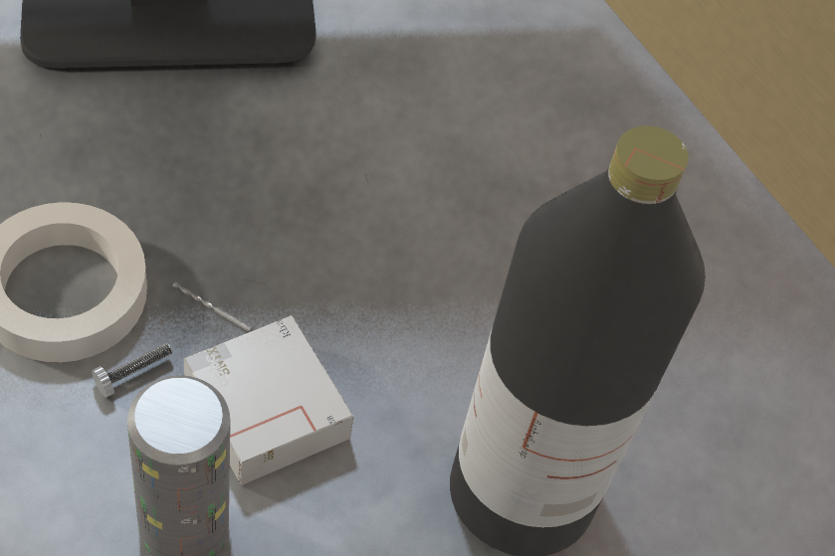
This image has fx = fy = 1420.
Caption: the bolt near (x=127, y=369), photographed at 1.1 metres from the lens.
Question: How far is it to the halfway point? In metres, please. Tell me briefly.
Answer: That would be 0.55 metres.

